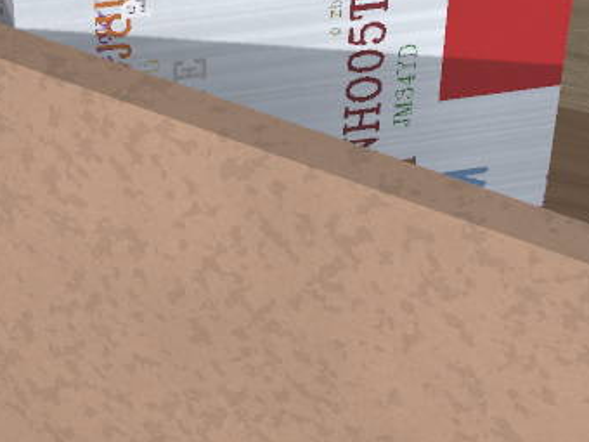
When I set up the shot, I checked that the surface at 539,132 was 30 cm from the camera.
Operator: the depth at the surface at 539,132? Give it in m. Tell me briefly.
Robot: 0.3 m.
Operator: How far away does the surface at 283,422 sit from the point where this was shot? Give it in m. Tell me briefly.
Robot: 0.272 m.
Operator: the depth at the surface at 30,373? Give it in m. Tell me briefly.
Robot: 0.294 m.
